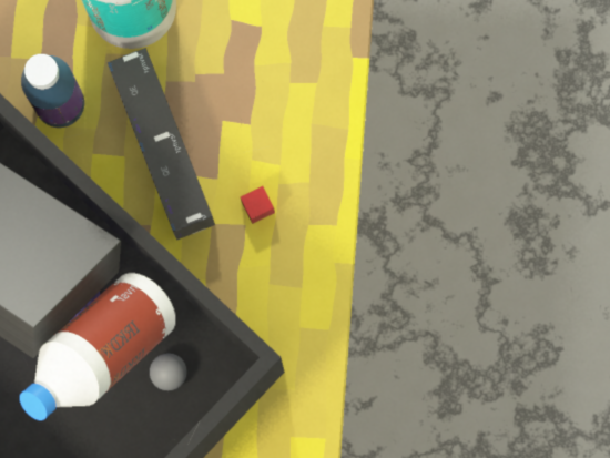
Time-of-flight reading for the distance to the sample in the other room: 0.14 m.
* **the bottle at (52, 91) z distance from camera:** 1.91 m.
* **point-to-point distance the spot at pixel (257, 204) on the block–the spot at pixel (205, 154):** 0.08 m.
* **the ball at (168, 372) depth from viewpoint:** 1.93 m.
